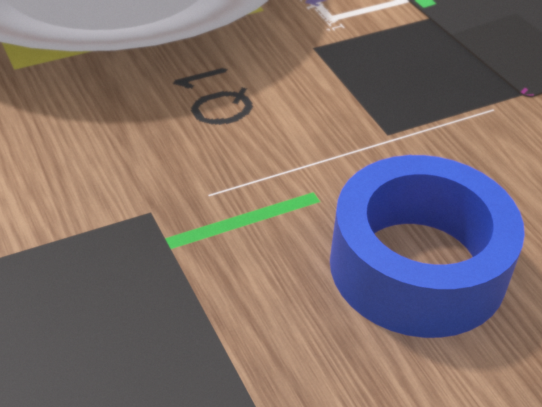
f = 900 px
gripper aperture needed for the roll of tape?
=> around 1.8 in
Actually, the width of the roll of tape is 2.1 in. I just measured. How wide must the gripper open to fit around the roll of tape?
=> 2.1 in
